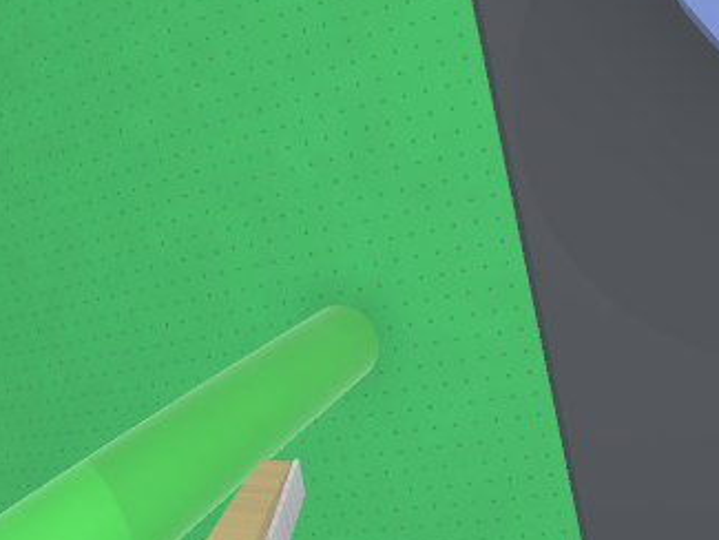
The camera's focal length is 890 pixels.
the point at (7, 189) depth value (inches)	46.1
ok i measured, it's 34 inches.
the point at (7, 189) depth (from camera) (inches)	34
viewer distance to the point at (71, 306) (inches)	33.9
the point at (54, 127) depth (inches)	32.6
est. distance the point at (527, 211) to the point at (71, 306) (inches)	30.9
